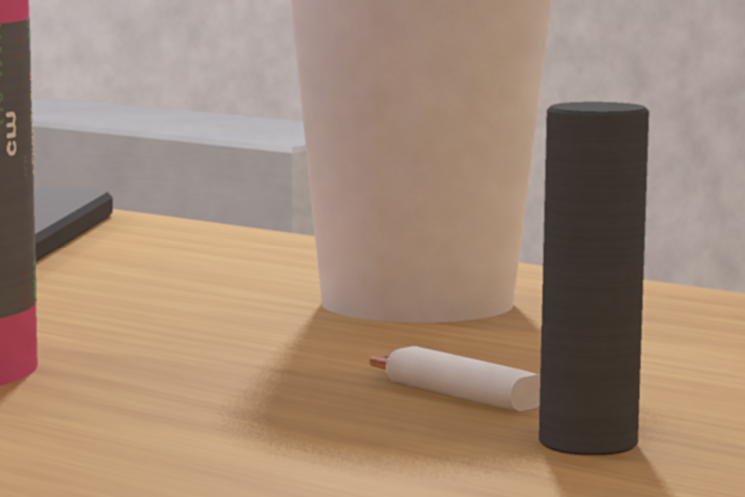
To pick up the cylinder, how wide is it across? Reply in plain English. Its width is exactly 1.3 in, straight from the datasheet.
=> Width-wise, the cylinder comes in at 1.3 in.
